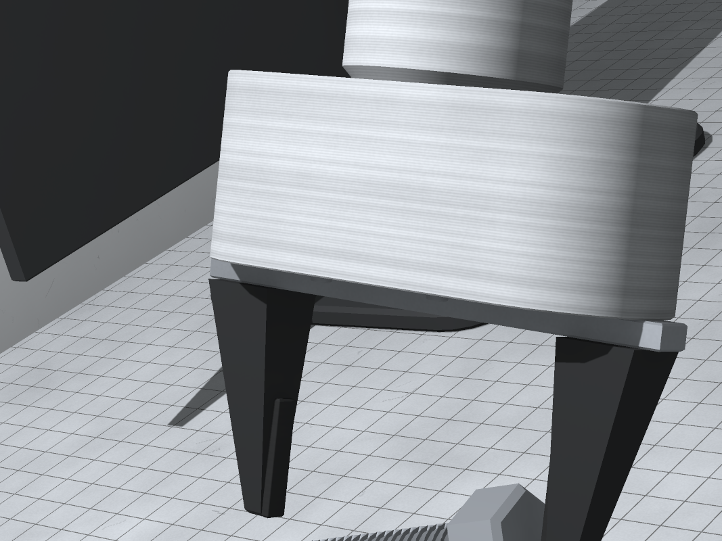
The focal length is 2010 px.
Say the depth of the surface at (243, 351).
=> 19 inches
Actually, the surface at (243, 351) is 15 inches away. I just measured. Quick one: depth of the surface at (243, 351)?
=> 15 inches
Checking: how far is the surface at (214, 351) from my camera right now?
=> 28 inches
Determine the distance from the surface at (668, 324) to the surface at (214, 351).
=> 15 inches
